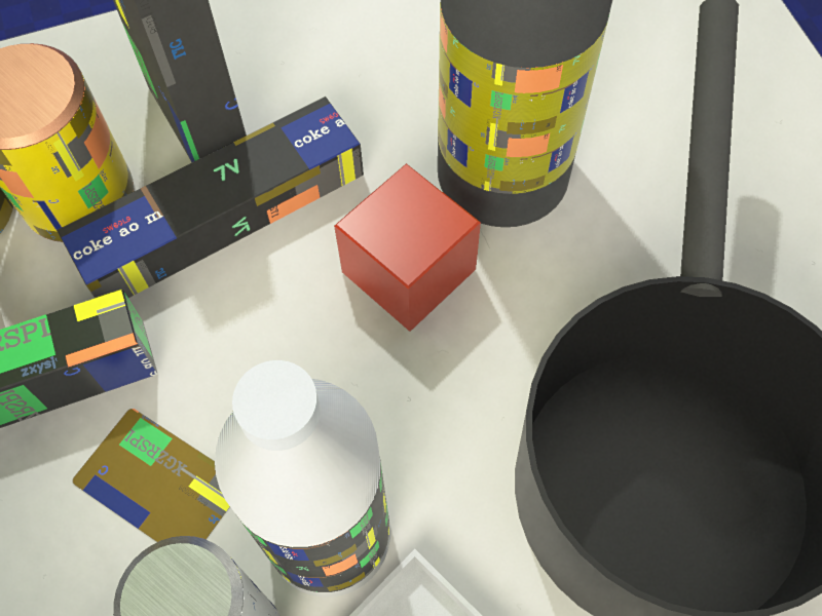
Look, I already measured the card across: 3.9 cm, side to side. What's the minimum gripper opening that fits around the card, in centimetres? 3.9
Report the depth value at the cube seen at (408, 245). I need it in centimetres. 39.2
